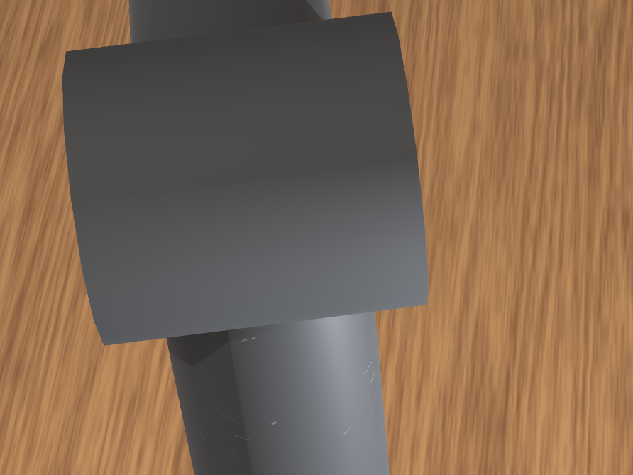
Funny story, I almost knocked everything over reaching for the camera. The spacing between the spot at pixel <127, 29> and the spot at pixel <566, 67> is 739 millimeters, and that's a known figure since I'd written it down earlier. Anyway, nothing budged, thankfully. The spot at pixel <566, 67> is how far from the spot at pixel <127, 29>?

739 millimeters

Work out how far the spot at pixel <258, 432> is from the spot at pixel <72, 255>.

approx. 1932 millimeters

